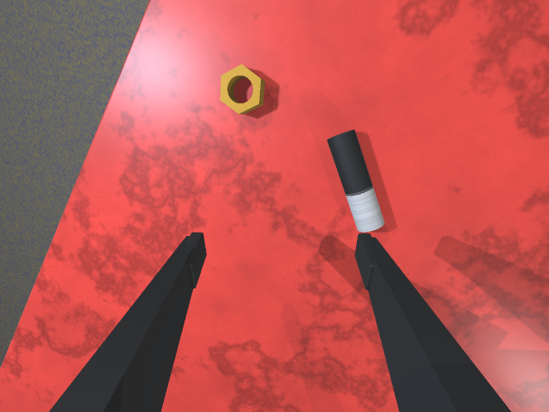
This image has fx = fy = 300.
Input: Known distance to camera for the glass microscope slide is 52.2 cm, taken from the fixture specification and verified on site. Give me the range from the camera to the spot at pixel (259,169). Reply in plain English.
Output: 21.8 cm.
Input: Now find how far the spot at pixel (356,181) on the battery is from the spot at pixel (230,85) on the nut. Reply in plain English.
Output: Estimated: 10.2 cm.
